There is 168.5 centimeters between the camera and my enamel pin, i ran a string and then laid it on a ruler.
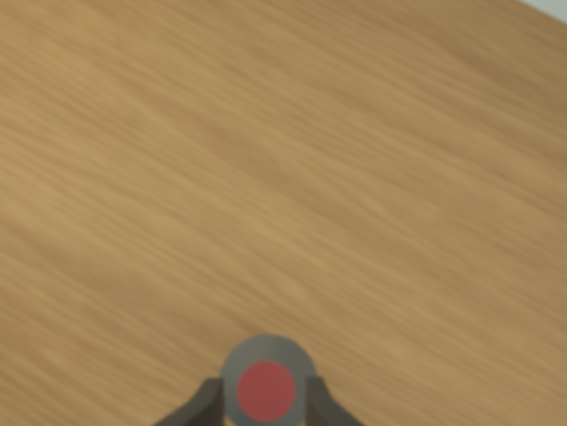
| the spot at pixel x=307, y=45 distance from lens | 48.5 centimeters |
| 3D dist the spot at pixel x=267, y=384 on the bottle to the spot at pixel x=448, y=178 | 32.6 centimeters |
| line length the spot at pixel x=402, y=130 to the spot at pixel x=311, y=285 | 20.5 centimeters |
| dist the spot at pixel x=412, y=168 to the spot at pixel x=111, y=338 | 35.4 centimeters |
